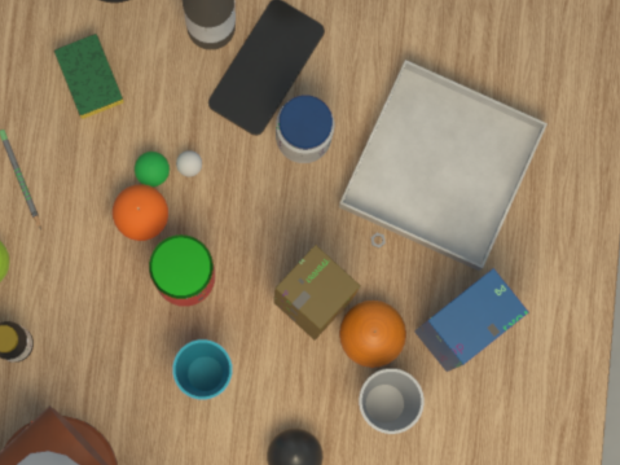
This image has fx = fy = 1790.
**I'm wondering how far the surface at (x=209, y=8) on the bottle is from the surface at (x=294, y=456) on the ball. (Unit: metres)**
0.5 meters

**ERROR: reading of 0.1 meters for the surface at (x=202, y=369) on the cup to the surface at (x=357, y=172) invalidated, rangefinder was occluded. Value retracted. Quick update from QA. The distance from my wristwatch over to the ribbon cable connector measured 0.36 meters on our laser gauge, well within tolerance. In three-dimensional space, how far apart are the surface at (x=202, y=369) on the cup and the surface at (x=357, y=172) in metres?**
0.3 meters

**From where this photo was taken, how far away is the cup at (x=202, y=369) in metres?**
2.1 meters

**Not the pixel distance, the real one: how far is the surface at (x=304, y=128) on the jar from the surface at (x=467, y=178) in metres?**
0.2 meters

